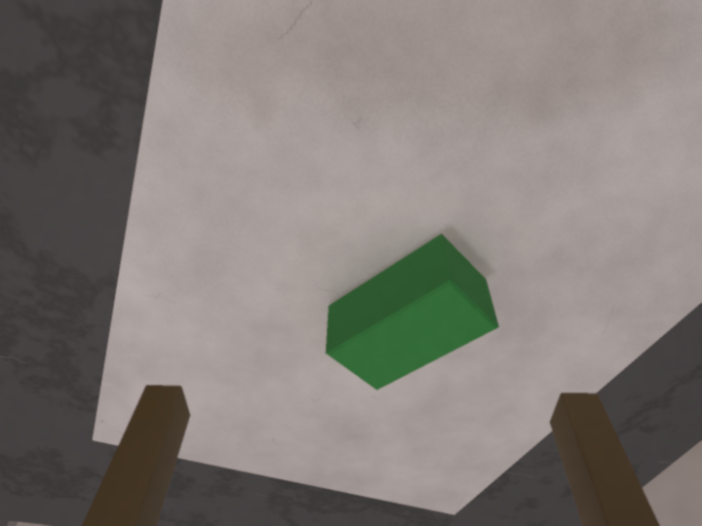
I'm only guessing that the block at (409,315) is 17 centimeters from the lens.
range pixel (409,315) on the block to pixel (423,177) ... 5.4 centimeters
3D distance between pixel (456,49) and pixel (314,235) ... 9.3 centimeters
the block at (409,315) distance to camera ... 21.4 centimeters
